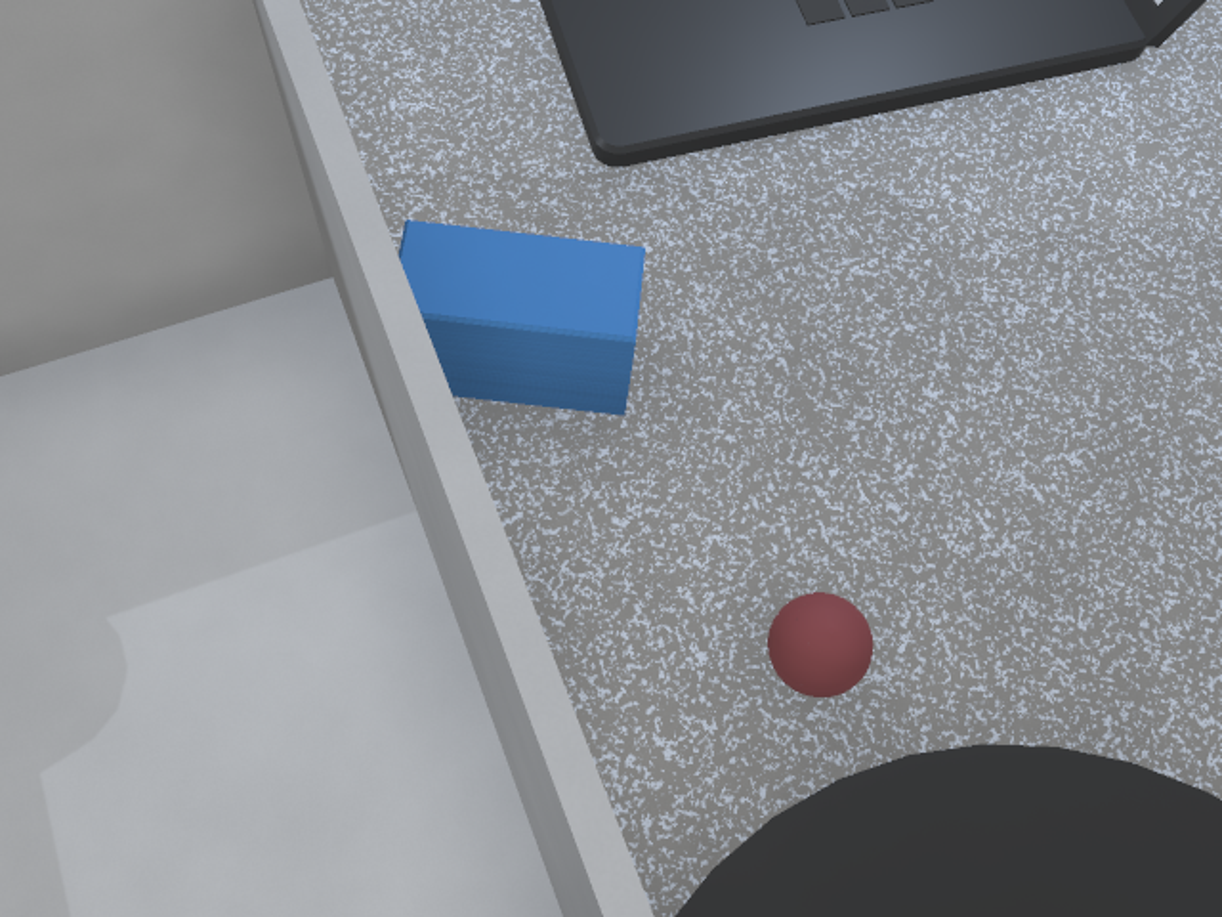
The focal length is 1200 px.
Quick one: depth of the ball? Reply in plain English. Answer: Relative to the camera, the ball sits at a depth of 35 centimeters.
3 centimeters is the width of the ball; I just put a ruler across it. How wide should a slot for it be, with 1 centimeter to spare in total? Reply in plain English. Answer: That comes to 4 centimeters.
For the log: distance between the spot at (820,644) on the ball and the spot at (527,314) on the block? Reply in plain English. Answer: The direct distance between the spot at (820,644) on the ball and the spot at (527,314) on the block works out to 13 centimeters.
